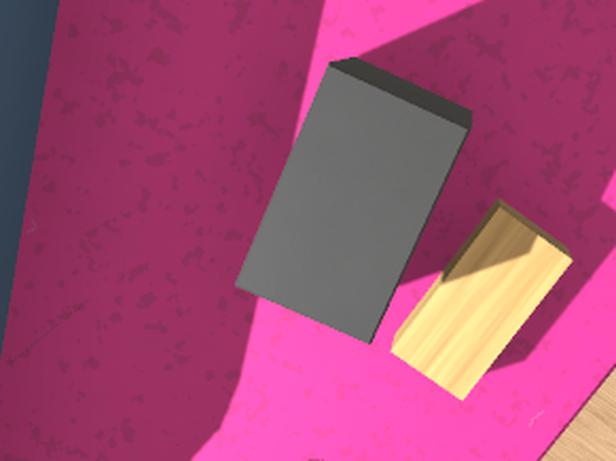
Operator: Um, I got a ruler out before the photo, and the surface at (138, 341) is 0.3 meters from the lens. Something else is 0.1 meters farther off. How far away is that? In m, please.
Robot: 0.4
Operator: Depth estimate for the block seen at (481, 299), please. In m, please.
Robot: 0.259
